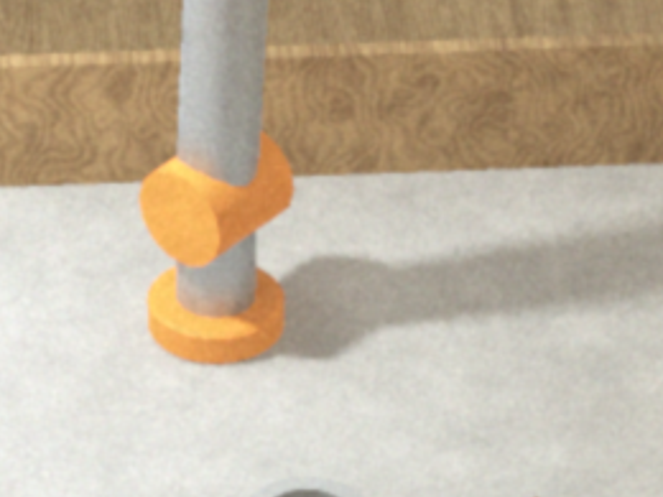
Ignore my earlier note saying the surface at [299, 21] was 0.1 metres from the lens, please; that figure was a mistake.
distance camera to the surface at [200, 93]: 4.2 metres
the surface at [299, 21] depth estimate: 6 metres
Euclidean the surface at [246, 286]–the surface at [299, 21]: 1.7 metres
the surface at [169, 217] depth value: 4.3 metres
